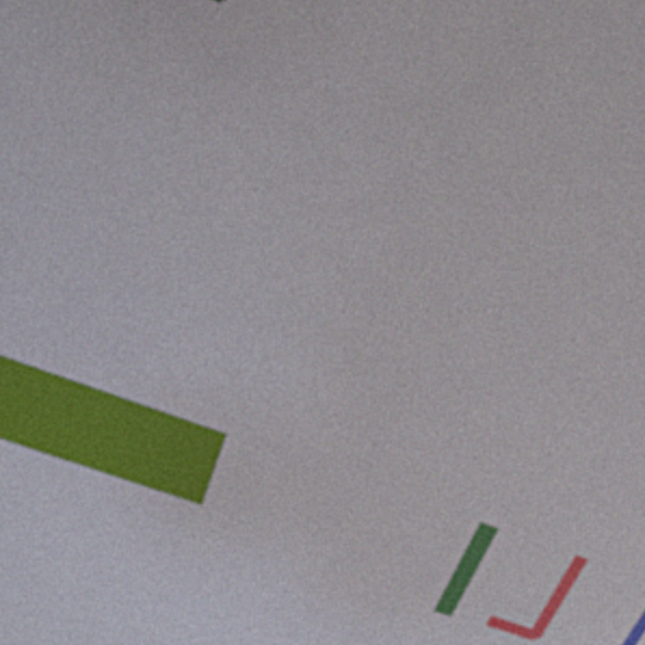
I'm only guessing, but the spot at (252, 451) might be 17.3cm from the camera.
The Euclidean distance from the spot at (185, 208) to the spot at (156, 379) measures 2.9cm.
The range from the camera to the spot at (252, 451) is 14.4cm.
